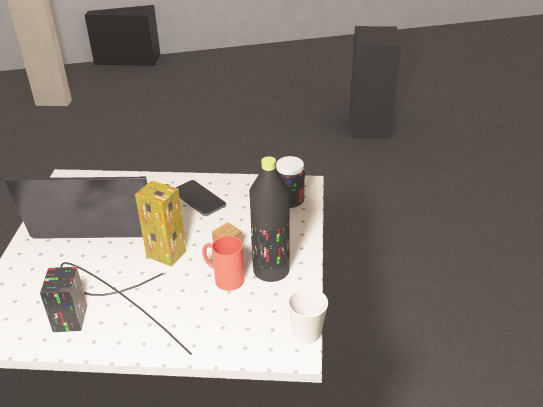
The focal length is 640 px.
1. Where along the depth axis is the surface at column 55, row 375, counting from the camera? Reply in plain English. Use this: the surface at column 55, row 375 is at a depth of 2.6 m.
The range from the camera to the surface at column 55, row 375 is 2.6 m.
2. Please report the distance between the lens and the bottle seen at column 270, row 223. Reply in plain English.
Relative to the camera, the bottle seen at column 270, row 223 sits at a depth of 1.53 m.
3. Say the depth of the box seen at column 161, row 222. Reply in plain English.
The distance from the camera to the box seen at column 161, row 222 is 1.62 m.
